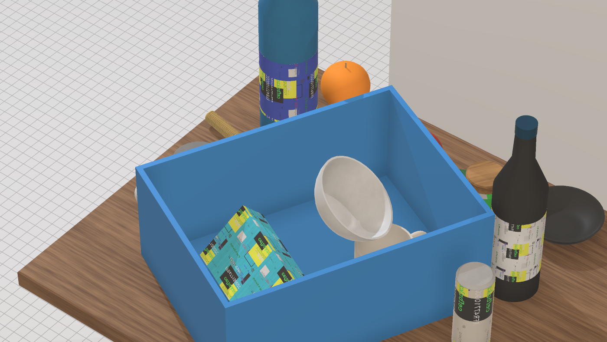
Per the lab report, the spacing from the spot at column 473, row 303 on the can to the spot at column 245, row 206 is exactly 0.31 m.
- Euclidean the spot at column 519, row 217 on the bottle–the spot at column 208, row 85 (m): 1.43
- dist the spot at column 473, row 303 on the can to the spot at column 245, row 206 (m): 0.31
